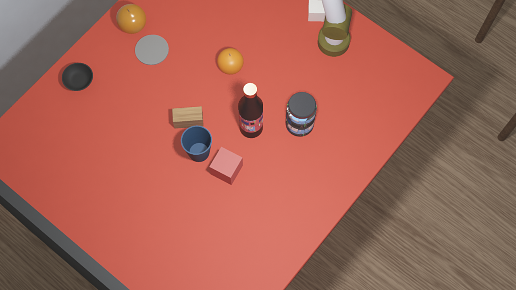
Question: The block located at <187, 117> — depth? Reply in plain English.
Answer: Approximately 1.95 m.

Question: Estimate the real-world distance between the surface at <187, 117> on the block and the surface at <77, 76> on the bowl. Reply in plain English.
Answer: They're about 0.32 m apart.

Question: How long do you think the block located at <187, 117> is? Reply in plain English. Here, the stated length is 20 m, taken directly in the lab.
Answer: 20 m can't be right. It looks like about 0.08 m.

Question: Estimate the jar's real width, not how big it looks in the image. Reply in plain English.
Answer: 0.07 m, roughly.

